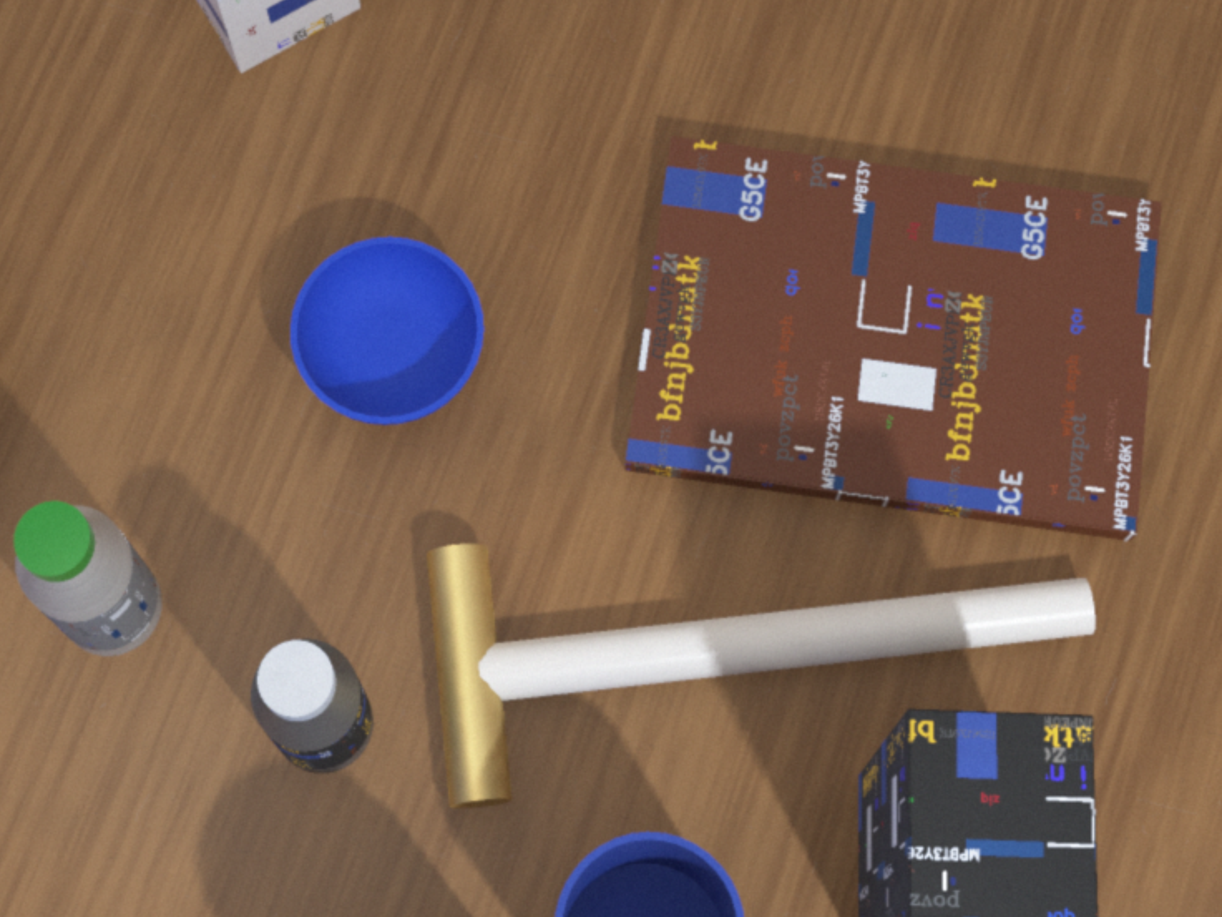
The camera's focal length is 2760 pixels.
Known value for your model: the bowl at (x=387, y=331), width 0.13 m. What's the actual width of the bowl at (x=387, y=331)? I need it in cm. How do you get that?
Physical size = 13.0 cm, as given
Answer: 13.0 cm
